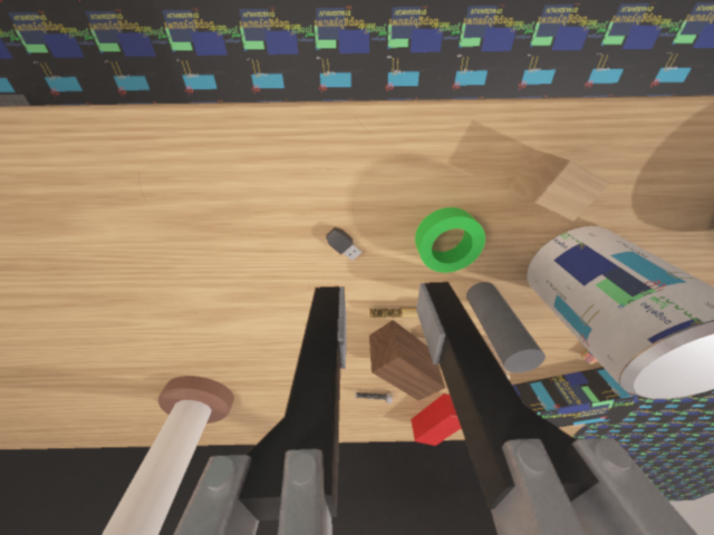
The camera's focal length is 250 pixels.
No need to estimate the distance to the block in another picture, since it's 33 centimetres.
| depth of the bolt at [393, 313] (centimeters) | 25 |
